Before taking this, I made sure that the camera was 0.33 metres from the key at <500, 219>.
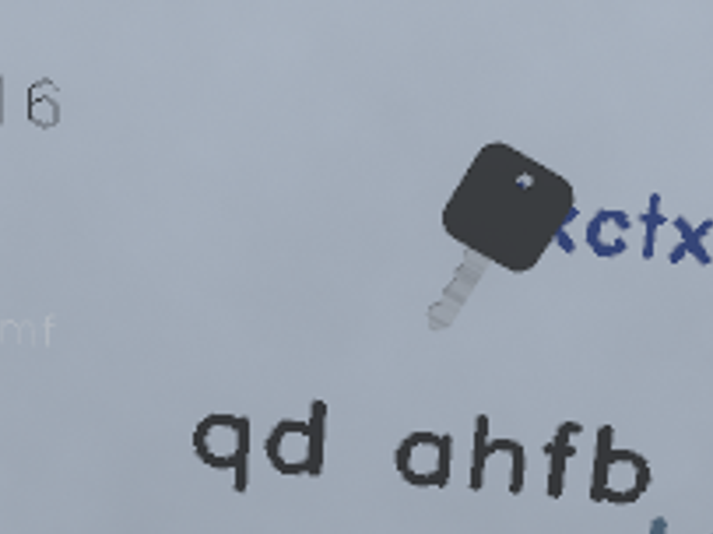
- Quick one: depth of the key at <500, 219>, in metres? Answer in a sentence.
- Measured from the camera, the key at <500, 219> is 0.33 metres away.
